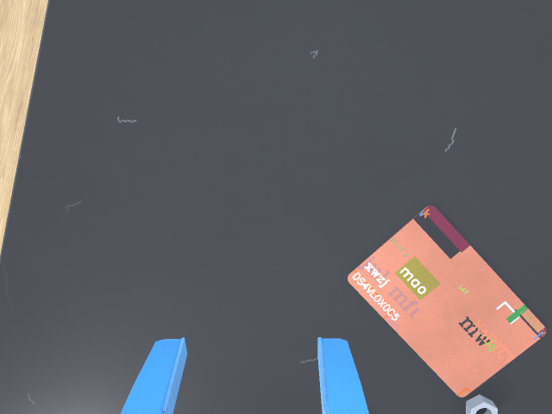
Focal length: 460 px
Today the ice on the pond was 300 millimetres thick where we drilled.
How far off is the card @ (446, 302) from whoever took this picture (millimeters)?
220 millimetres.
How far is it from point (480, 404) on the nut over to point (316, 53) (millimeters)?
185 millimetres.
